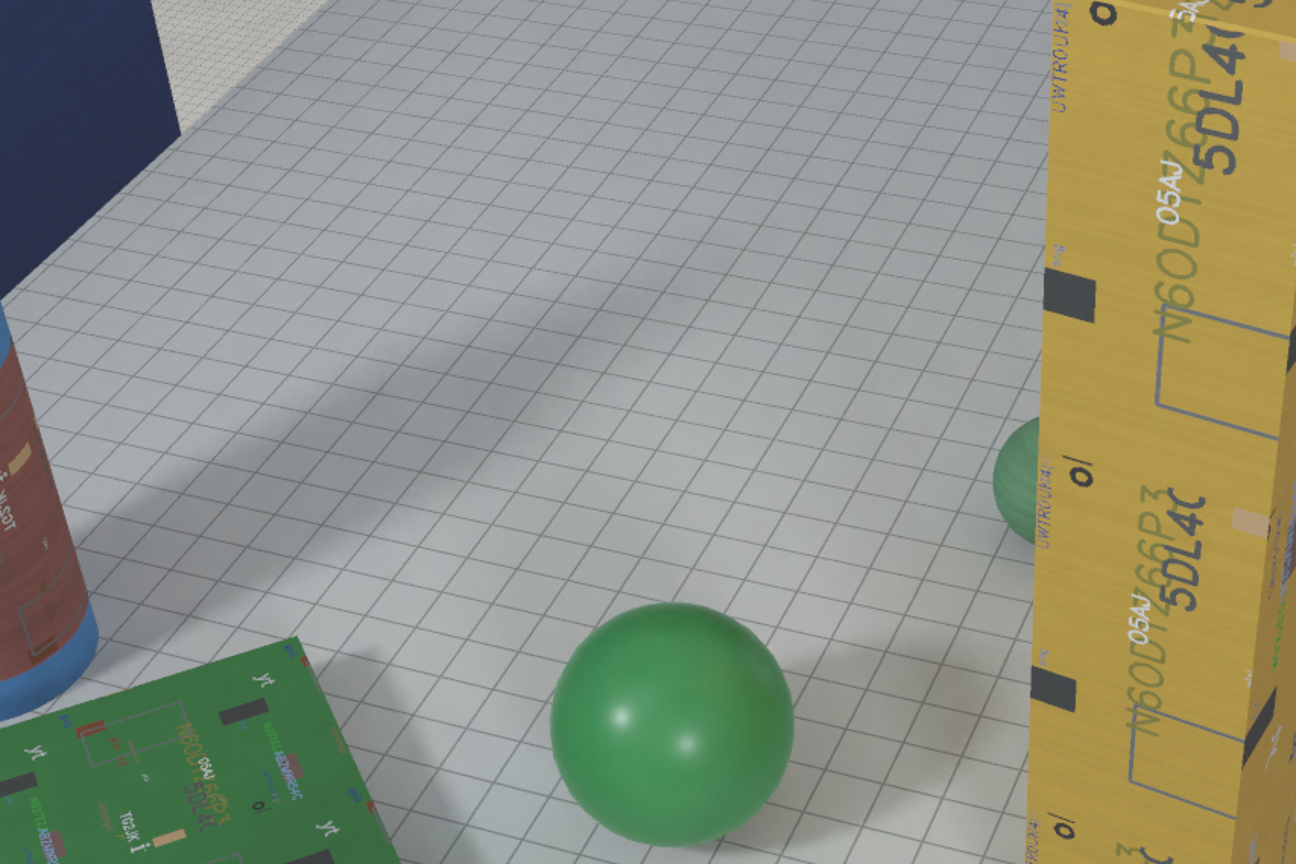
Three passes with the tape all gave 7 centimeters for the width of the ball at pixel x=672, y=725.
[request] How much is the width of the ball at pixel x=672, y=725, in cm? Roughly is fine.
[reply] 7 centimeters
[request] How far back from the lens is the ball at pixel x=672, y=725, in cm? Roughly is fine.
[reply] about 68 centimeters
